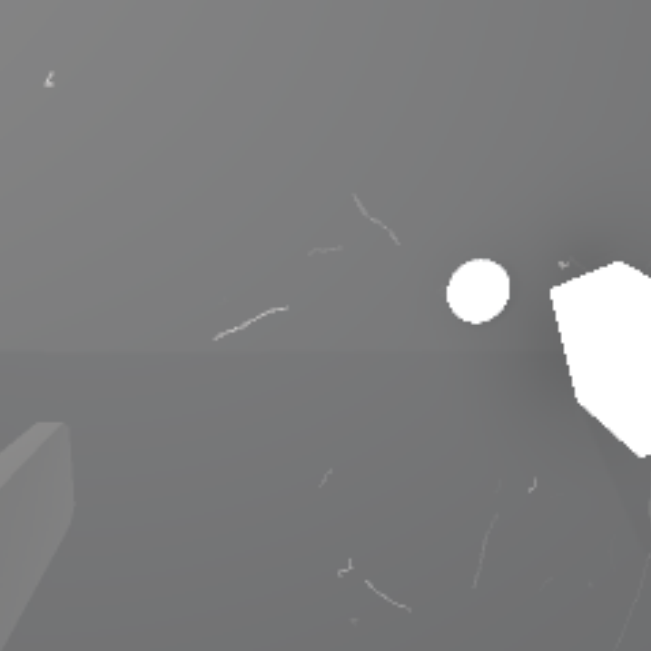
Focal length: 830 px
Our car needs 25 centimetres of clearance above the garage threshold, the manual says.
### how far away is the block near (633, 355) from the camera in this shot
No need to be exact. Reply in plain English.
The block near (633, 355) sits about 22 centimetres away.

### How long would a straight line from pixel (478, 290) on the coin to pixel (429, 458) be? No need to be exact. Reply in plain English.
Straight line: 6 centimetres.

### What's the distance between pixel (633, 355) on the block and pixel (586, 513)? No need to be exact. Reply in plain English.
Estimated: 8 centimetres.

